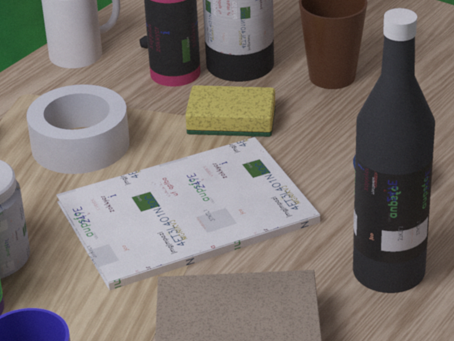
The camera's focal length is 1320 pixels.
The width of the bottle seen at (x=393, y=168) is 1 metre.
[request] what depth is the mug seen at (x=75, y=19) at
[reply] 1.65 metres.
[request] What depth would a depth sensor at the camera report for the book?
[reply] 1.43 metres.
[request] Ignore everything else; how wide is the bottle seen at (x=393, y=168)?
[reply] Roughly 0.07 metres. The 1 metre figure must have the wrong number or unit.
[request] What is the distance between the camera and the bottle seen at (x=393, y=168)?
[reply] 1.25 metres.
